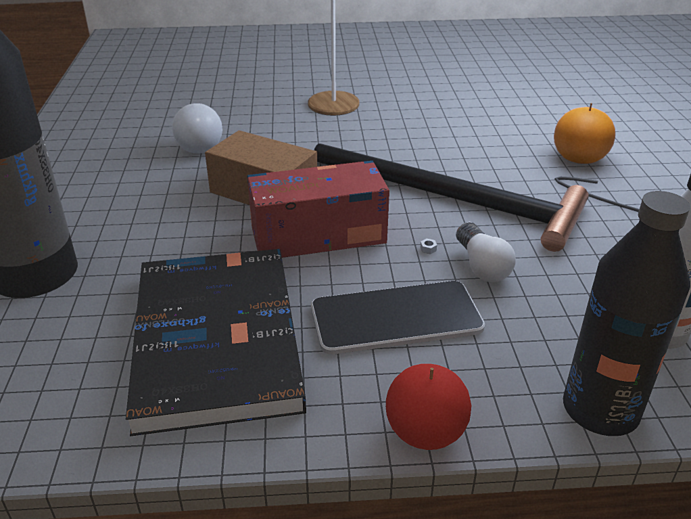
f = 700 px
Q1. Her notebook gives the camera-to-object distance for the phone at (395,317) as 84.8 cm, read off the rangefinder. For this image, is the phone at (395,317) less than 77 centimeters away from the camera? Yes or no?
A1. no

